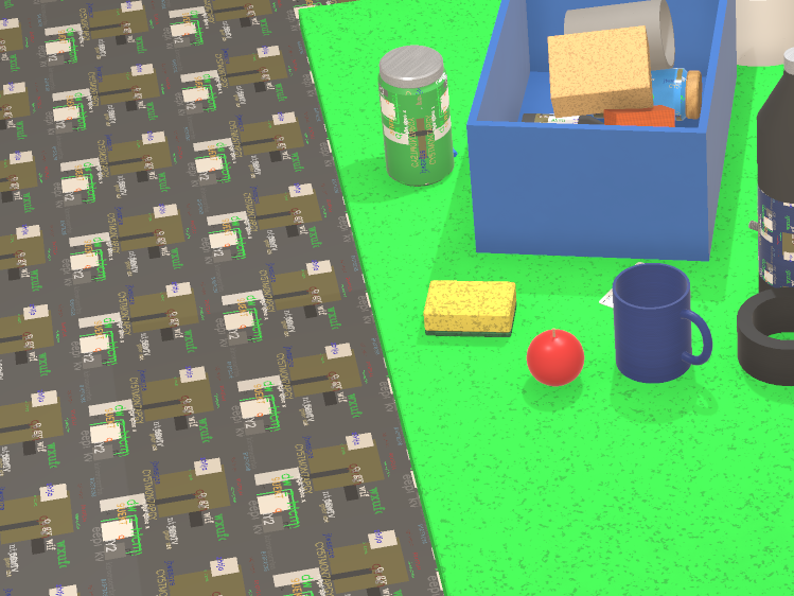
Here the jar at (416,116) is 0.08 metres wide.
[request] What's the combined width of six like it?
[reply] Going by the figure you gave, it's 0.48 metres.
